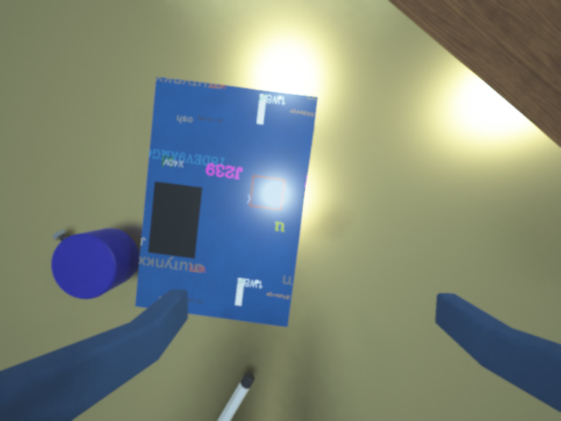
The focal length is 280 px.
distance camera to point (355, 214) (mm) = 234
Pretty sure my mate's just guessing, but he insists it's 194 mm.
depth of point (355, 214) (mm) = 234
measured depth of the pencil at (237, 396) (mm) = 239
